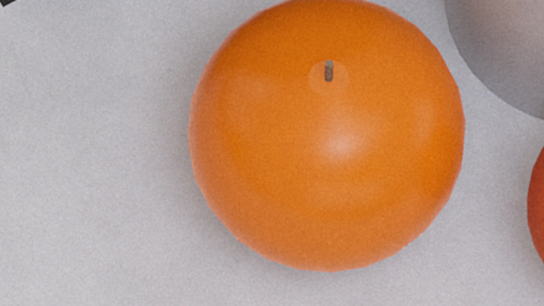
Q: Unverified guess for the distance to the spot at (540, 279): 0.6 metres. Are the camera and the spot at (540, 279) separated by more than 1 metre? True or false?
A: True
